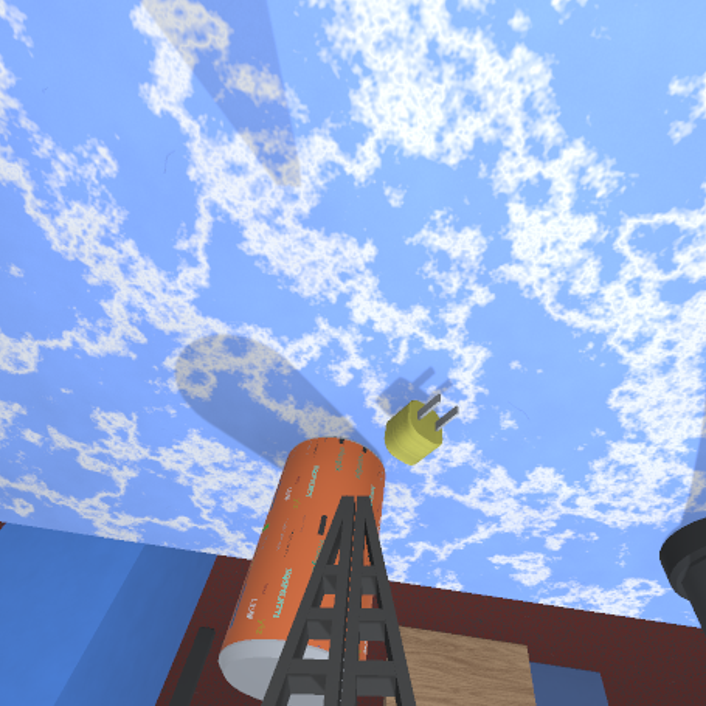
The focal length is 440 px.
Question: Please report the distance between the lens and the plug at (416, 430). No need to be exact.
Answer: Around 9 inches.

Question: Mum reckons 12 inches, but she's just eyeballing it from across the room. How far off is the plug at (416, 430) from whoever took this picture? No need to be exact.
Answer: Around 9 inches.

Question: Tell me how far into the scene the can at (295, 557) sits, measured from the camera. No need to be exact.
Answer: Around 8 inches.

